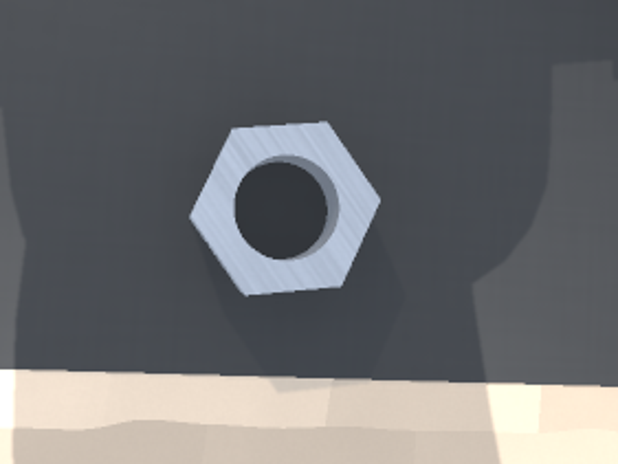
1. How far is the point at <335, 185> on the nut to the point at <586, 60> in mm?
Approximately 68 mm.
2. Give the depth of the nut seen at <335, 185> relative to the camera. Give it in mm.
It's roughly 207 mm from the lens.
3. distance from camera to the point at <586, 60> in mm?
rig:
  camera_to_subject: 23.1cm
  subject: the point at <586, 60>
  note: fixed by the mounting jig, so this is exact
The depth is 231 mm.
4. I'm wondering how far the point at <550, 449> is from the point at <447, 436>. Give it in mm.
23 mm
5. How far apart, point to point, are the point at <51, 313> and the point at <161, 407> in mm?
29 mm
